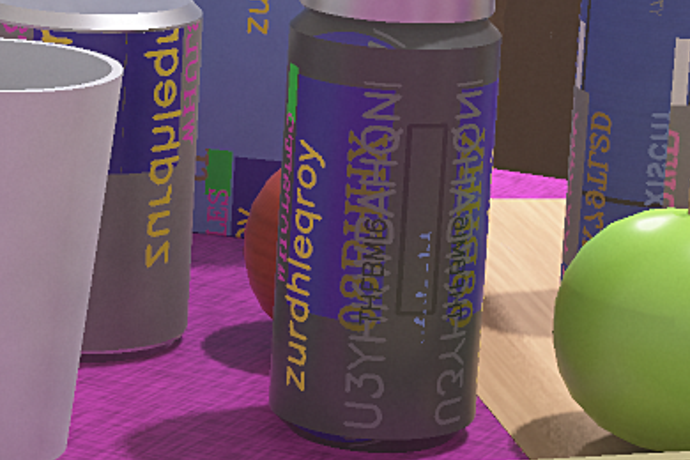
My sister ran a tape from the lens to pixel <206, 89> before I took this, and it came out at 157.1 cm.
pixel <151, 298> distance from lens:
136.7 cm
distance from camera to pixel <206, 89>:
157.1 cm
